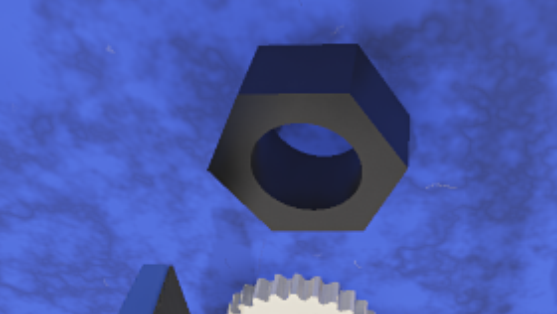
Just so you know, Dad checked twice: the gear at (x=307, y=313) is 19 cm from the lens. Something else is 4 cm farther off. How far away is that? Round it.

23 cm

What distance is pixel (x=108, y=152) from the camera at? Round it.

Approximately 17 cm

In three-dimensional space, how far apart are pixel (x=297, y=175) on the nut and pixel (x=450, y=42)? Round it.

Approximately 5 cm

